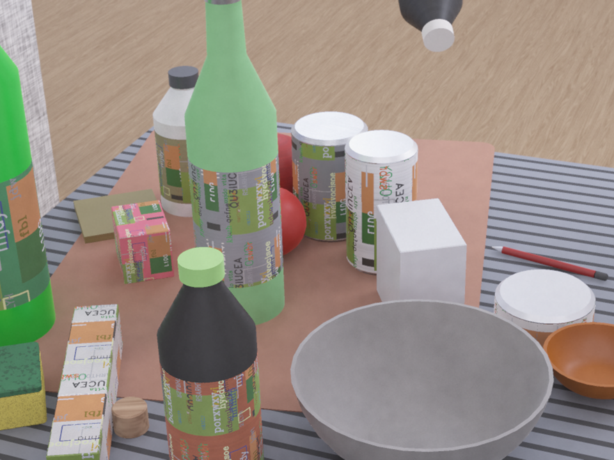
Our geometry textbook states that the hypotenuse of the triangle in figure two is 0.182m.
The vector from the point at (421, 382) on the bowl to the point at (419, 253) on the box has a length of 0.108m.
